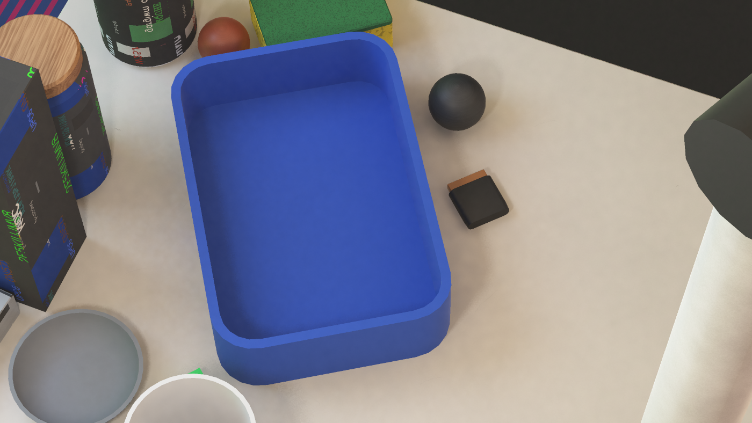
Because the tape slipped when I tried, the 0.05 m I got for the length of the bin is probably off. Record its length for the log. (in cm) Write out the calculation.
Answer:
Depth: about 140.8 cm
Edges: (283, 43), (344, 369)
Span in pixels = sqrt((344 - 283)^2 + (369 - 43)^2) = 332 px
Focal length: about 1970 px
Real span = depth * span in pixels / focal length = 140.8 * 332 / 1970 = 23.7 cm
